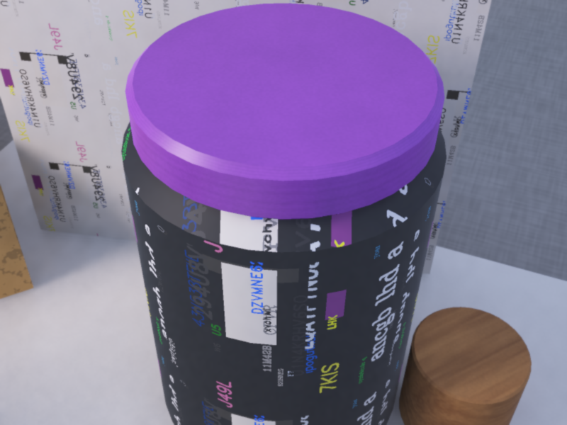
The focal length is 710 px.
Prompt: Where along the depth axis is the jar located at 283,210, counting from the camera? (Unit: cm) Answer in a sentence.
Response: Along the camera's viewing axis, the jar located at 283,210 is 15.5 cm out.

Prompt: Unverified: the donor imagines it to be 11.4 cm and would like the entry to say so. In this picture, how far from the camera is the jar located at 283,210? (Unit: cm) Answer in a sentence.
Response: Seen from the camera, the jar located at 283,210 lies at a depth of 15.5 cm.

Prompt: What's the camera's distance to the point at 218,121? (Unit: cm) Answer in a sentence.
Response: The point at 218,121 has a depth from the camera of 16.1 cm.

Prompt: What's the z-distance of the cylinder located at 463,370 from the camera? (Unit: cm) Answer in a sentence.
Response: The distance from the camera to the cylinder located at 463,370 is 22.9 cm.

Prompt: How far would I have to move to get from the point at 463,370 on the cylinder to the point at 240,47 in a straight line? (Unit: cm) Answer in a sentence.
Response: Taking depth into account, the point at 463,370 on the cylinder and the point at 240,47 are 12.5 cm apart.

